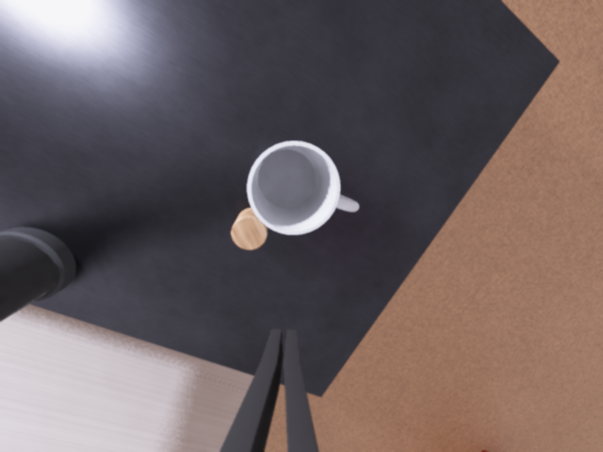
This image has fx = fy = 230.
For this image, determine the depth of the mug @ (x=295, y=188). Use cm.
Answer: 29.8 cm
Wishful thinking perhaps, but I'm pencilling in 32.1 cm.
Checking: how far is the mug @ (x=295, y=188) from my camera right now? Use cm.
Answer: 29.8 cm
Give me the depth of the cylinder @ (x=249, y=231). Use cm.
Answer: 26 cm
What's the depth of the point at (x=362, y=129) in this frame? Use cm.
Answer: 29.2 cm
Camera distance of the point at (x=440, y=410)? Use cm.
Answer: 137.9 cm
